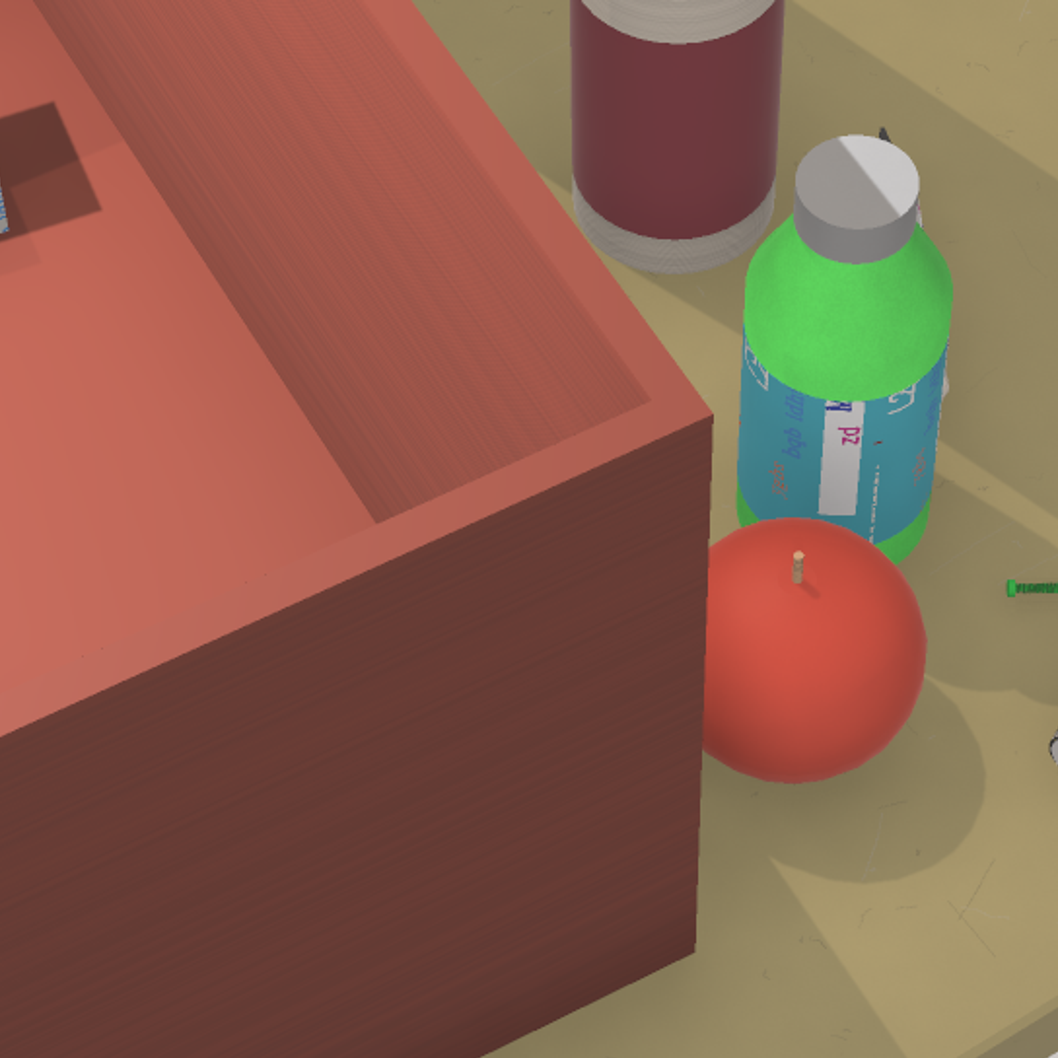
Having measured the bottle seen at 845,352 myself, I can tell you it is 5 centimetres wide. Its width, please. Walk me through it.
Actual size = 5.0 cm, as given
There's nothing to calculate: the width is 5.0 cm.
